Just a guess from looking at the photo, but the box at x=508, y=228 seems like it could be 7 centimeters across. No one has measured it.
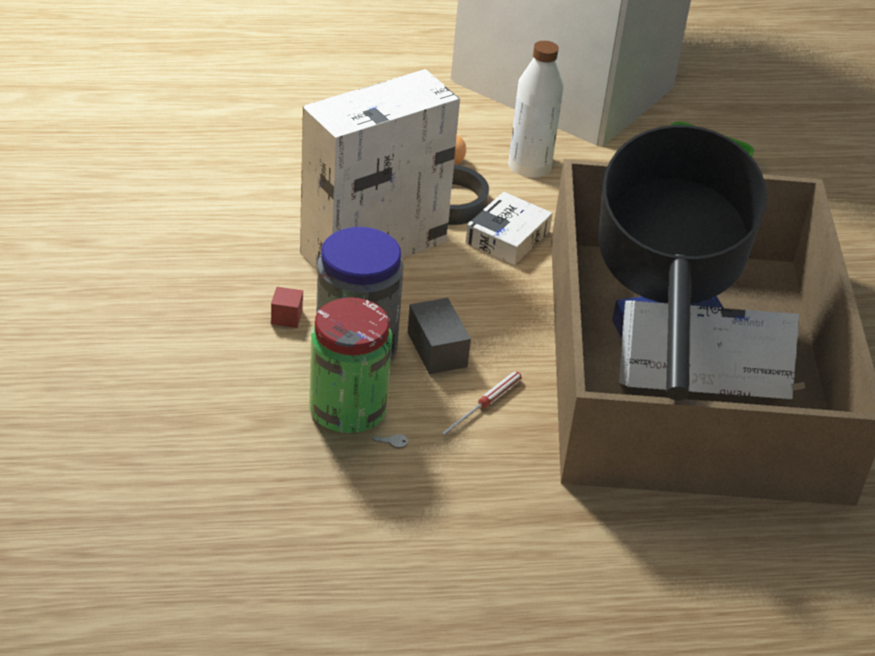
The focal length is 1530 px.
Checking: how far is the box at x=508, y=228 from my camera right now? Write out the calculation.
Actual span ≈ 7.8 cm
Endpoints: (478, 214), (538, 241)
Span in pixels = sqrt((538 - 478)^2 + (241 - 214)^2) = 66 px
Depth = focal length * actual span / span in pixels = 1530 * 7.8 / 66 = 180.8 cm
